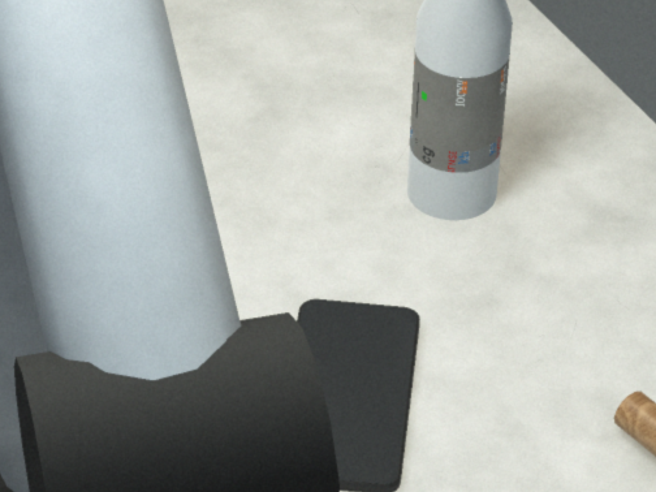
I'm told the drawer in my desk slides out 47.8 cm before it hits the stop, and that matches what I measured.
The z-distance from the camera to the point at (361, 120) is 149.2 cm.
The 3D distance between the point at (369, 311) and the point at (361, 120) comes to 20.8 cm.
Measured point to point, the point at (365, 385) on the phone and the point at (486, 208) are 19.4 cm apart.
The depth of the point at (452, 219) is 140.9 cm.
